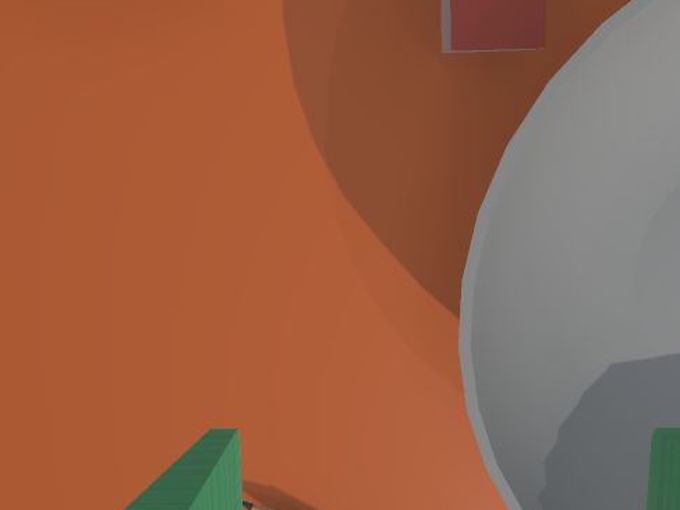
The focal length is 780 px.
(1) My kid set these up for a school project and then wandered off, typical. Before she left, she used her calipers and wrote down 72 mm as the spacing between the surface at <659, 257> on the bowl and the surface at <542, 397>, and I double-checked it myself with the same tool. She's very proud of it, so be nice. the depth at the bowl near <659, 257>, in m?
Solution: The camera sees the bowl near <659, 257> at a depth of 0.299 metres.
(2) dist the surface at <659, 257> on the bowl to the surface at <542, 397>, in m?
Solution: In the real scene, the surface at <659, 257> on the bowl and the surface at <542, 397> are separated by 0.072 metres, point to point.
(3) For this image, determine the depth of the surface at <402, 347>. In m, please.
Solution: The z-distance from the camera to the surface at <402, 347> is 0.319 metres.
